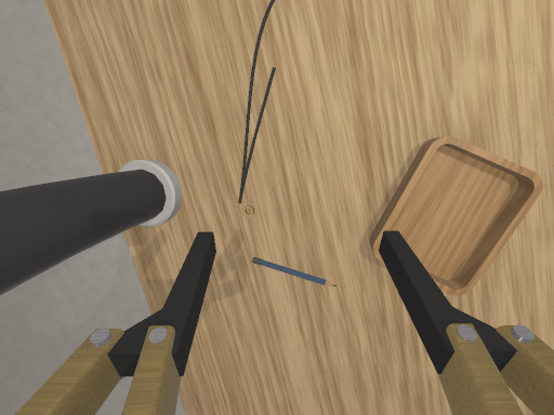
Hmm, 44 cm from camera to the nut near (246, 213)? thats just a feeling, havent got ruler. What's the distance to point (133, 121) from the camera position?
36.4 cm.
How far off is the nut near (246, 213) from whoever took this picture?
35.7 cm.
